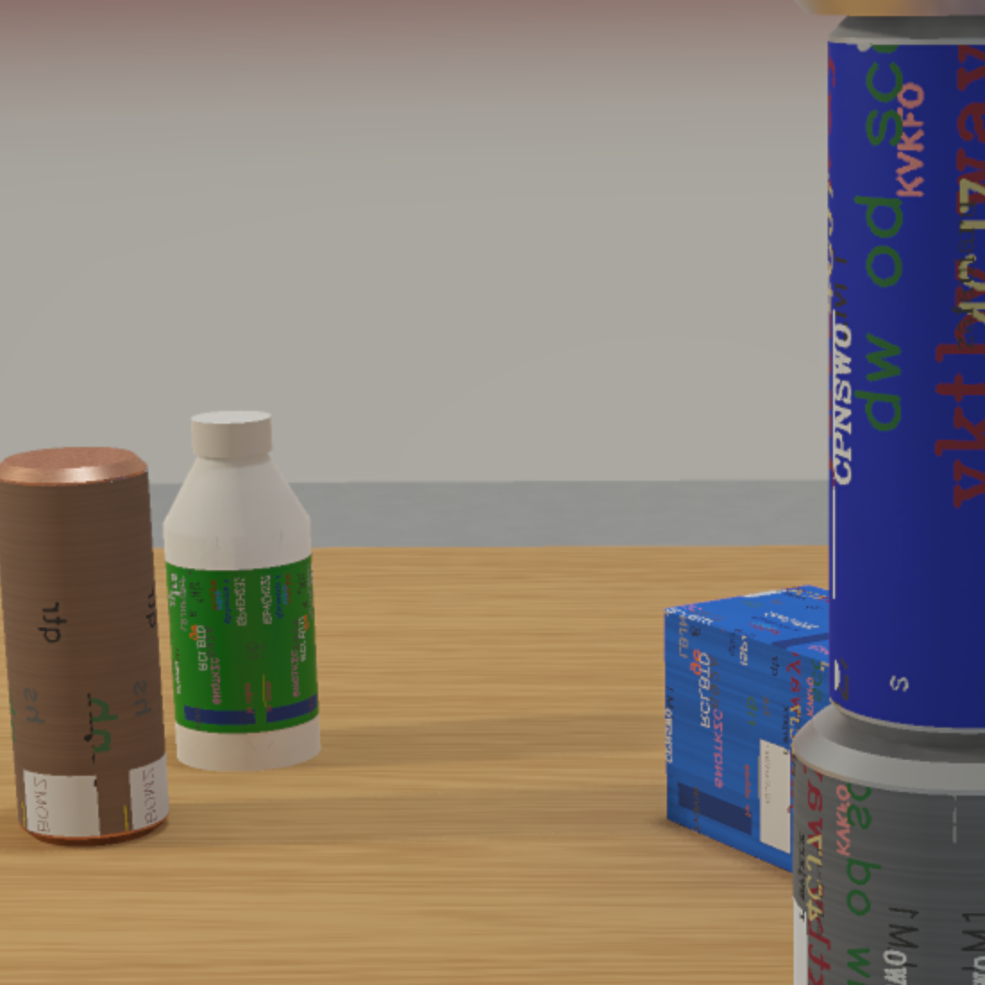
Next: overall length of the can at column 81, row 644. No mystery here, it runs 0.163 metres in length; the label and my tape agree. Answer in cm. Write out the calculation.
Real size ≈ 16.3 cm, as given
So the length is 16.3 cm.
